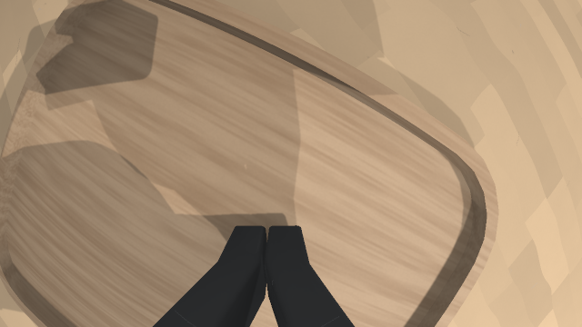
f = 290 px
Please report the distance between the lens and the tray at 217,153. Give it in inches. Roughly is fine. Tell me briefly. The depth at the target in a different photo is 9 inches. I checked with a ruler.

Roughly 4 inches from the viewpoint.

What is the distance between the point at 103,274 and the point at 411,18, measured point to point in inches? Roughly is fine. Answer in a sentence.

My estimate is 6 inches.

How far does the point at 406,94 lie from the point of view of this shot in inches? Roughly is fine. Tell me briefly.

Looks like 4 inches.

